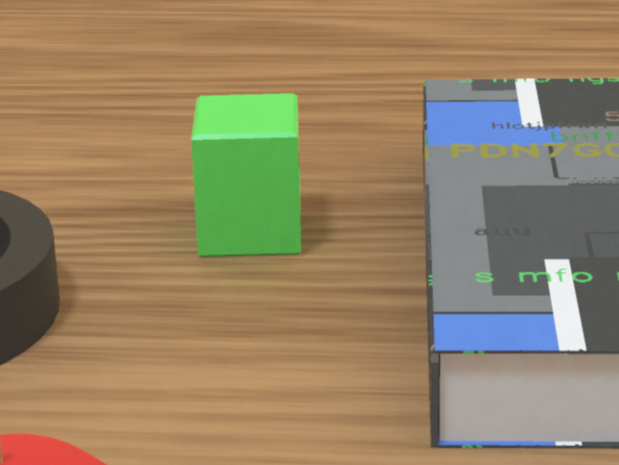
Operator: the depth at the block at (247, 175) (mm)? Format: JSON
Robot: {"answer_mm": 583}
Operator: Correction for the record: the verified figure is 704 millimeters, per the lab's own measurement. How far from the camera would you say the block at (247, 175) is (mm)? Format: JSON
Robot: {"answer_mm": 704}
